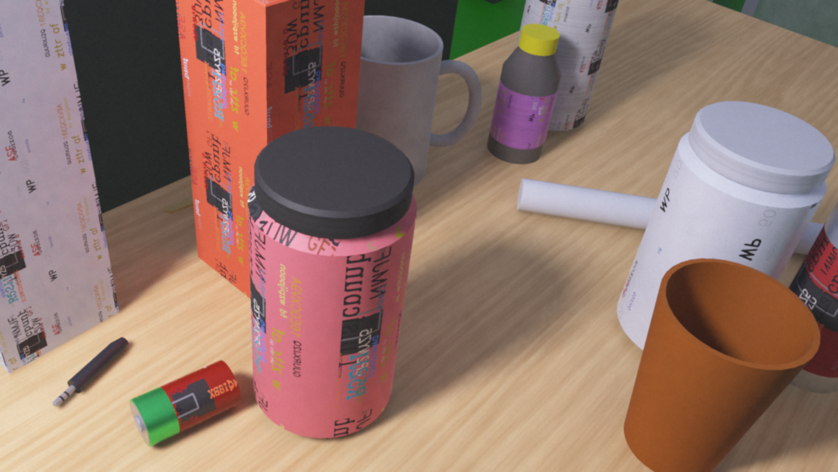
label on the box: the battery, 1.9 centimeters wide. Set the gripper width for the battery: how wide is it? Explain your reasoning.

Real size ≈ 1.9 cm, as given
There's nothing to calculate: the width is 1.9 cm.
